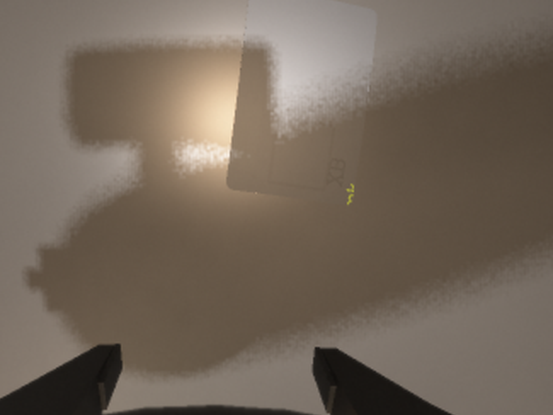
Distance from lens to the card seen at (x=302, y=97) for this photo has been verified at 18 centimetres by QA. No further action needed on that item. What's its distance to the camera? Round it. 18 centimetres
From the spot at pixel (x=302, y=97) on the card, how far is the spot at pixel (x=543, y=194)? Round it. roughly 14 centimetres
